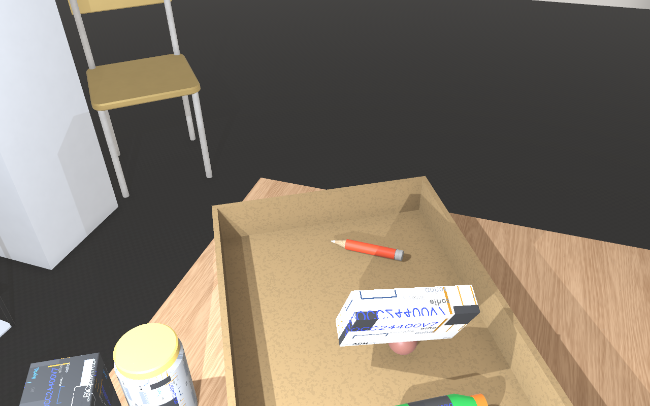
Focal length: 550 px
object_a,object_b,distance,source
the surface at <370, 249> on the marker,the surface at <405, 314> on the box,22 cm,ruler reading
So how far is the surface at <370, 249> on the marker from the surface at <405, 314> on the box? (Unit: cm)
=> 22 cm
